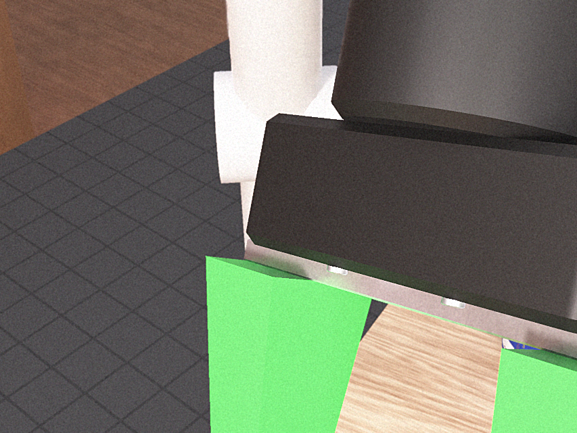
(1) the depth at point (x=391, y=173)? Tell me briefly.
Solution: Point (x=391, y=173) is at a depth of 20.2 cm.
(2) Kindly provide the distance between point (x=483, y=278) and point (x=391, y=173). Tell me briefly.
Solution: Straight-line distance, point (x=483, y=278) to point (x=391, y=173): 3.3 cm.
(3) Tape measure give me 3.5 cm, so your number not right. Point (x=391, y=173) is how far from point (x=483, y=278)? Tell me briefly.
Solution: A straight line from point (x=483, y=278) to point (x=391, y=173) would be 3.5 cm long.
